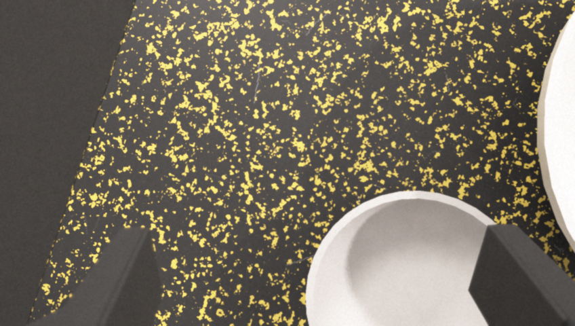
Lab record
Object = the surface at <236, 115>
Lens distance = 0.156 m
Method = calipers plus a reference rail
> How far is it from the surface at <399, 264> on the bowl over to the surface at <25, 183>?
roughly 0.833 m
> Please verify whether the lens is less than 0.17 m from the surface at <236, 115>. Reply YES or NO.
YES
